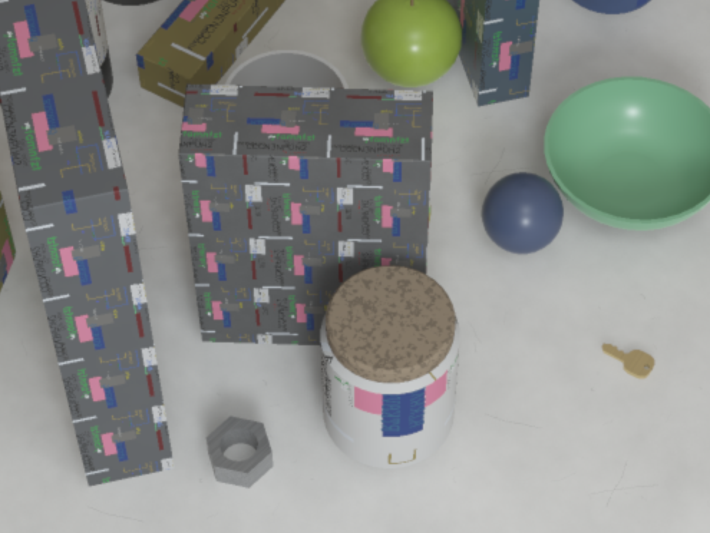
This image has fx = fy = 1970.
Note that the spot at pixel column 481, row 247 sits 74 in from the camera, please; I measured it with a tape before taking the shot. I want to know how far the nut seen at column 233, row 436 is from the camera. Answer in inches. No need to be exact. 69 in
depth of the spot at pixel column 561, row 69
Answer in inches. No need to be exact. 79 in
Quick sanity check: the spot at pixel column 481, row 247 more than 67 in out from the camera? yes
